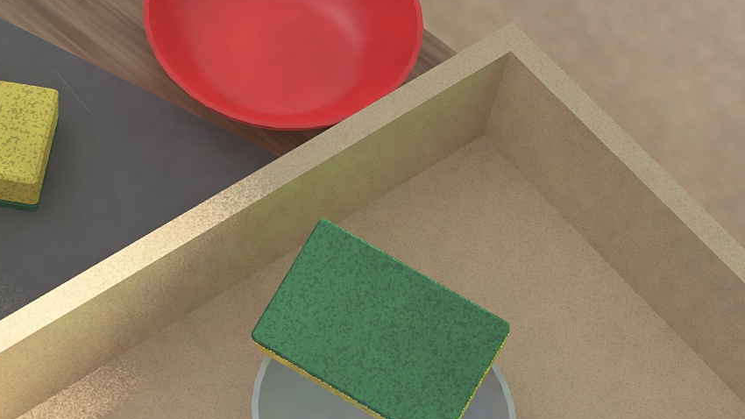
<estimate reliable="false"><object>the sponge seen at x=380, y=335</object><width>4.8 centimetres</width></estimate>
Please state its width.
6.6 centimetres
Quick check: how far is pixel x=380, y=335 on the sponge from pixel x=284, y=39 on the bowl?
25 centimetres
